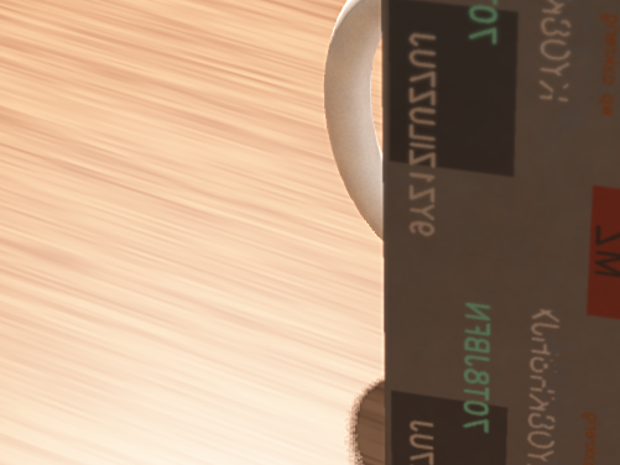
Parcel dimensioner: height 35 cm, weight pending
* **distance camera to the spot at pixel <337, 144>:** 53.6 cm
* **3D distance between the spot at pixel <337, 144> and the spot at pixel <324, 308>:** 4.8 cm
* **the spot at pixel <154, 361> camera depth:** 55.5 cm
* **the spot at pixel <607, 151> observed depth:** 27.9 cm
